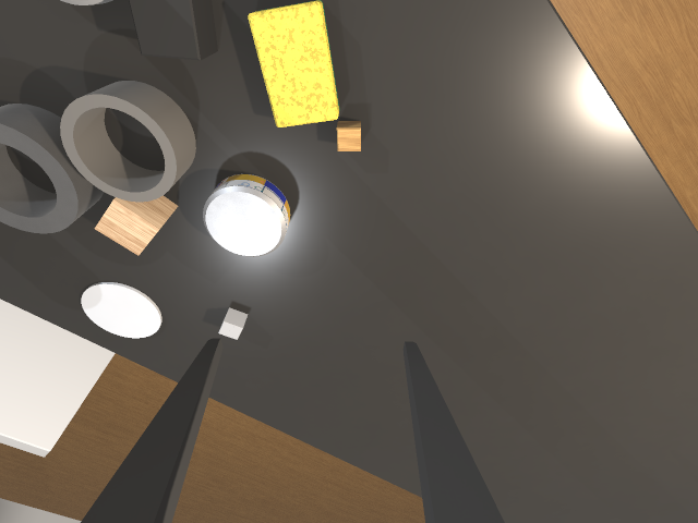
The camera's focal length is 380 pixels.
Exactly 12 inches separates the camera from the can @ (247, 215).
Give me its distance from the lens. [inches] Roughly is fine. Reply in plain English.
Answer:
The range from the camera to the can @ (247, 215) is 12 inches.
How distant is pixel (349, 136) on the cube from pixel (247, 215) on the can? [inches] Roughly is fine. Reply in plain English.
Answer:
As the crow flies, pixel (247, 215) on the can to pixel (349, 136) on the cube is 4 inches.
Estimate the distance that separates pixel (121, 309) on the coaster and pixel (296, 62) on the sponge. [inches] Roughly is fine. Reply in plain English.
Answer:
The straight-line distance between pixel (121, 309) on the coaster and pixel (296, 62) on the sponge is 13 inches.
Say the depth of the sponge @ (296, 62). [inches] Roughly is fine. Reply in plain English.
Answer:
The sponge @ (296, 62) is at a depth of 10 inches.
